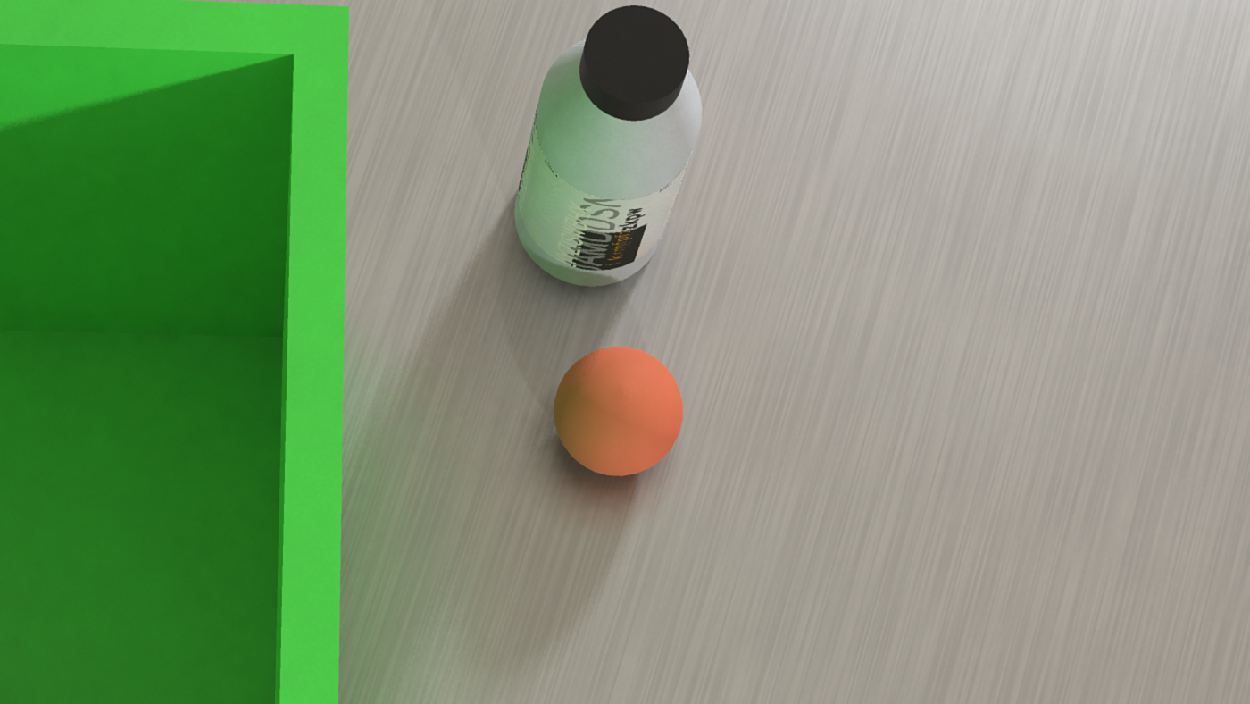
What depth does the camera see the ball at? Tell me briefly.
Measured from the camera, the ball is 0.935 m away.
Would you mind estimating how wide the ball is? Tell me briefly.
In reality, the ball is 0.039 m wide.
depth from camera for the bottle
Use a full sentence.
The distance from the camera to the bottle is 0.894 m.
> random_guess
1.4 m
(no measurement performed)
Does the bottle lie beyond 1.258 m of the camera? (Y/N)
N.
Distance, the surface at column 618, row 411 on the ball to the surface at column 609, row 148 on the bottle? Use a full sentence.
Between the surface at column 618, row 411 on the ball and the surface at column 609, row 148 on the bottle, the distance is 0.086 m.
